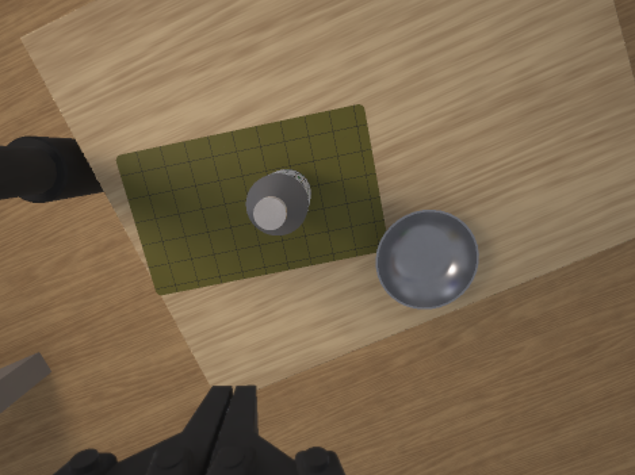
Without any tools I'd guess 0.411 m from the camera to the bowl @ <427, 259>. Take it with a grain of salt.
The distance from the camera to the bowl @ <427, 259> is 0.568 m.
